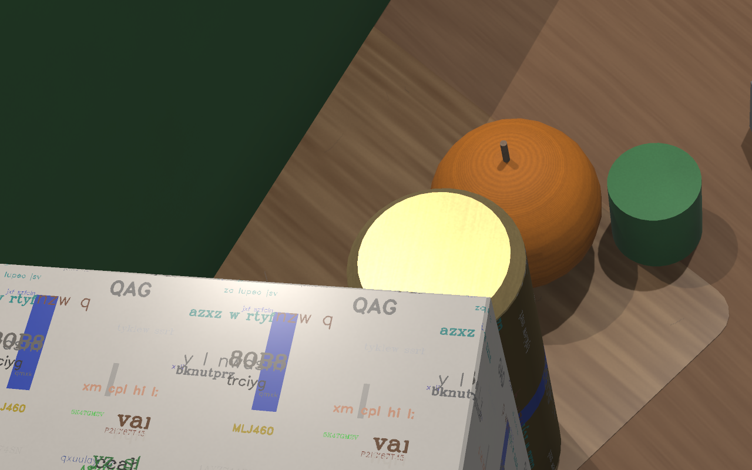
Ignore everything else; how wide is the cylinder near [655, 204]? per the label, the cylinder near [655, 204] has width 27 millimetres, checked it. 27 millimetres.
